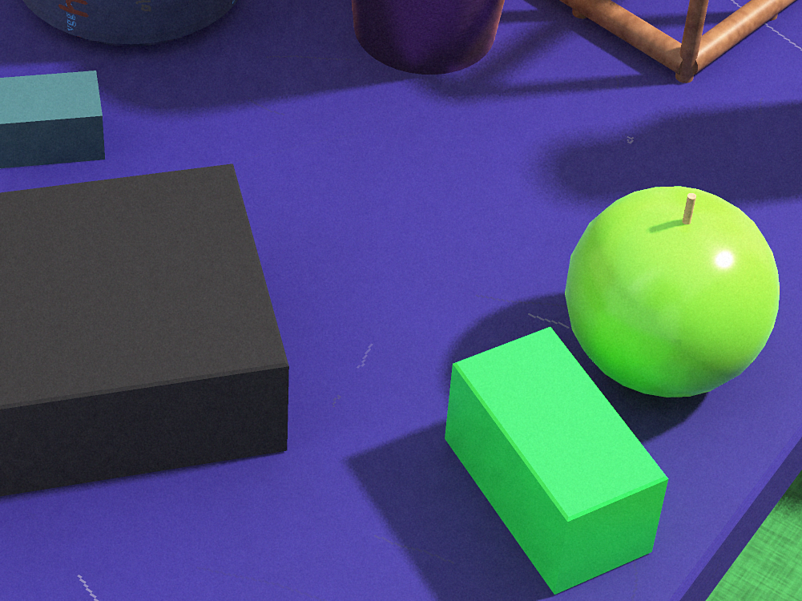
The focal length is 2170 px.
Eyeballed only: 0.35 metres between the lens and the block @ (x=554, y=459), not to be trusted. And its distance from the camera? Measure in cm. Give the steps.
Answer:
True size ≈ 4.5 cm
Opposite edges: (490, 501), (616, 412)
Size in pixels = √((616 − 490)² + (501 − 412)²) = 154 px
Distance from the camera = focal length × true size ÷ size in pixels = 2170 × 4.5 ÷ 154 = 63.4 cm
